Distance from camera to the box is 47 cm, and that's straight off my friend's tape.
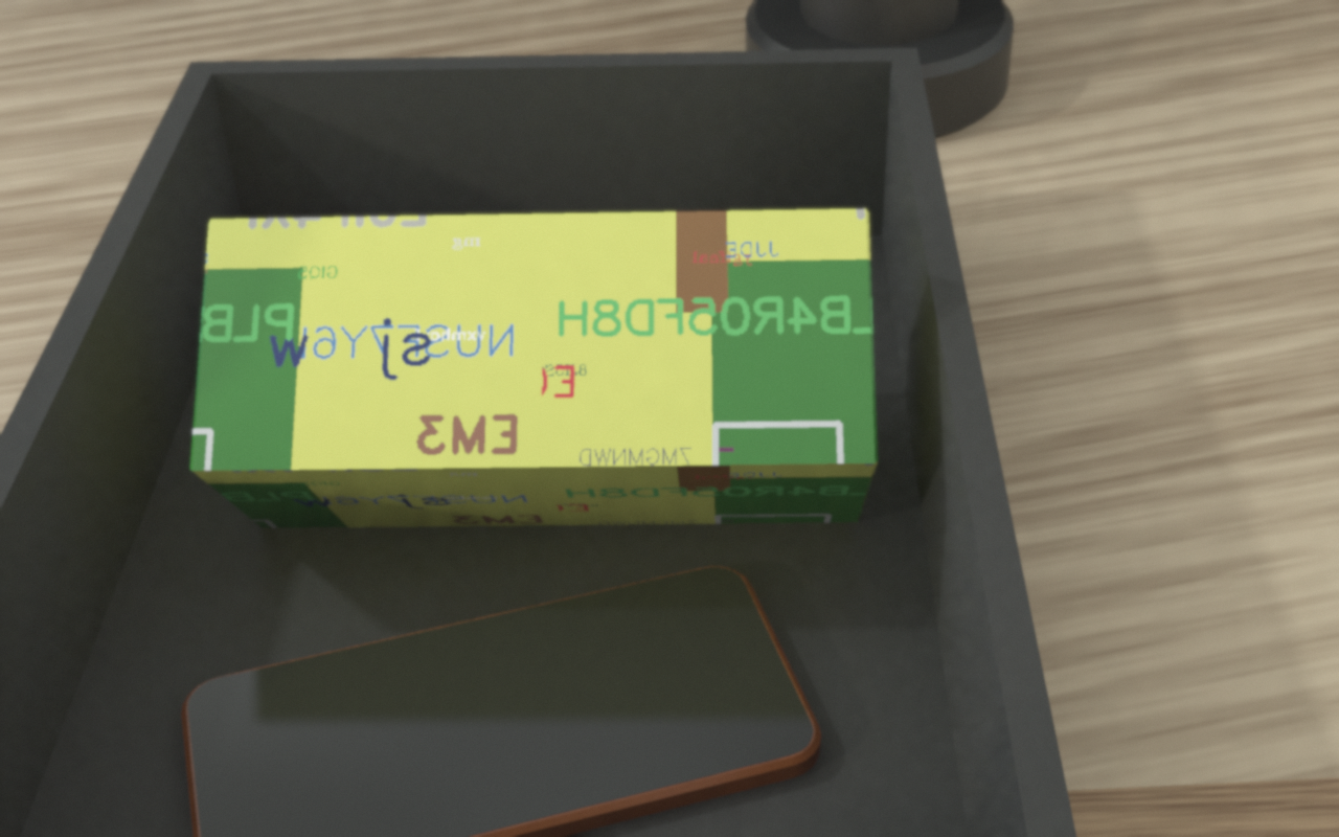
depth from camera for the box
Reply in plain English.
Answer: You said it's 47 cm.
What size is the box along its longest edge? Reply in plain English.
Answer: It's 18.3 cm long.
